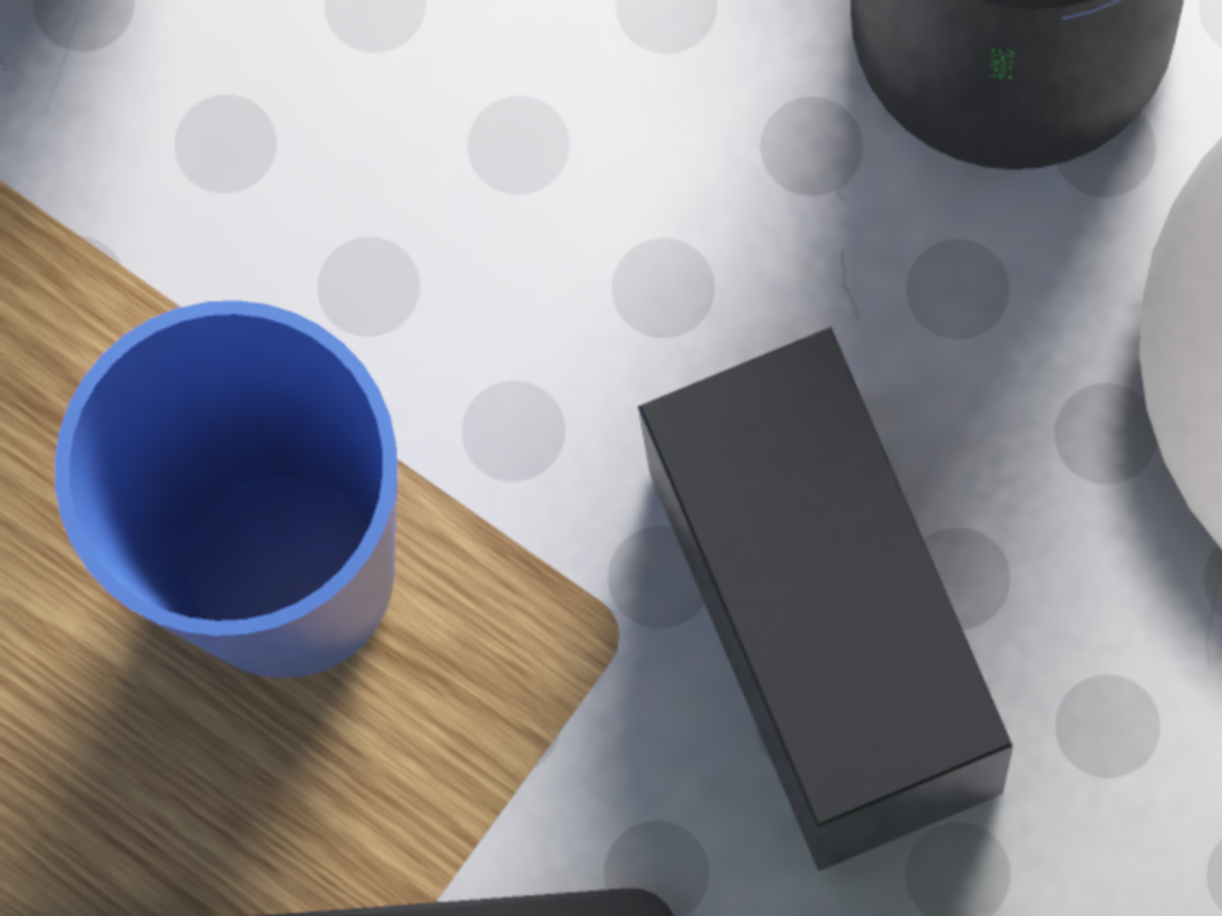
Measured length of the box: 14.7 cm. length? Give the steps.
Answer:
True size ≈ 14.7 cm (from the question)
Answer: 14.7 cm
